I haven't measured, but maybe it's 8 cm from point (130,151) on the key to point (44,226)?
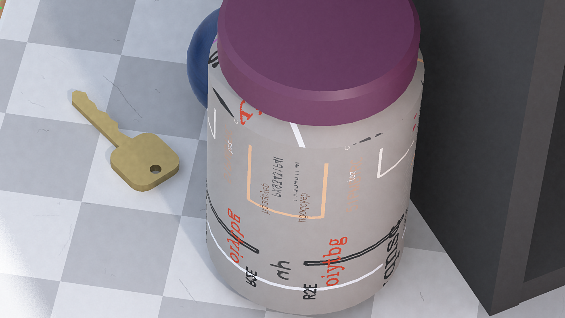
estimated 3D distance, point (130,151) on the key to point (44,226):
4 cm.
